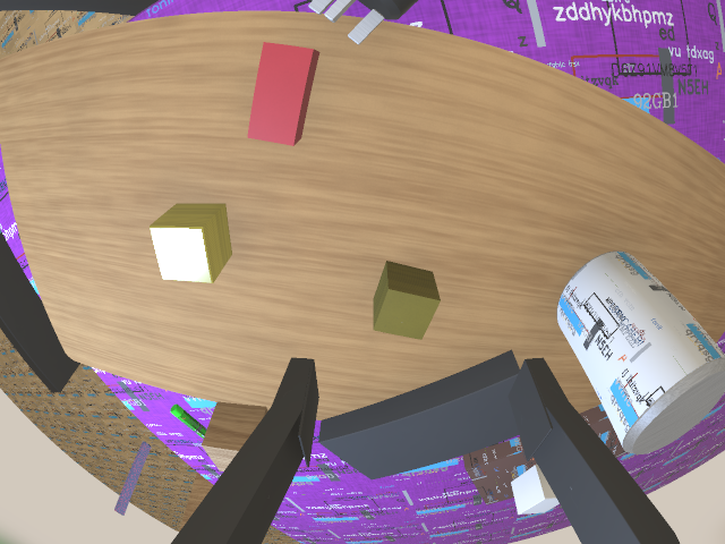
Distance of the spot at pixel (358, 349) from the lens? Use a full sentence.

Along the camera's viewing axis, the spot at pixel (358, 349) is 233 mm out.

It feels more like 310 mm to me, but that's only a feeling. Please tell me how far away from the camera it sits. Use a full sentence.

Seen from the camera, the spot at pixel (358, 349) lies at a depth of 233 mm.

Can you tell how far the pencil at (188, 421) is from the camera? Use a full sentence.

The camera sees the pencil at (188, 421) at a depth of 284 mm.

